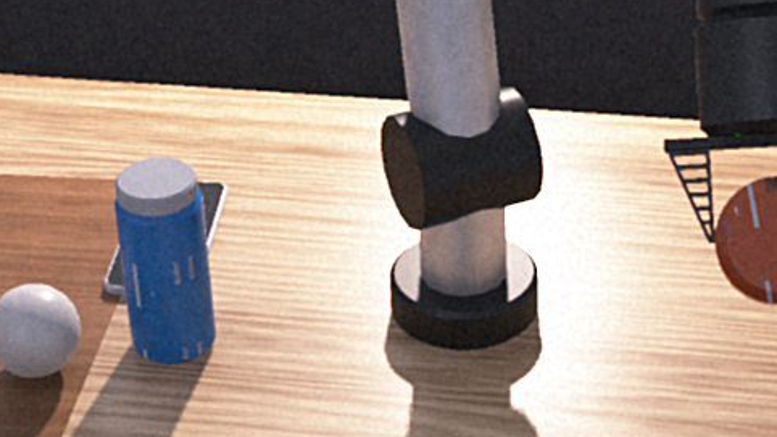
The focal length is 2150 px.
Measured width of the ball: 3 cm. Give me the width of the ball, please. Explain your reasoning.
Physical span = 3.0 cm (from the question)
No estimate is needed, so the answer is 3.0 cm.
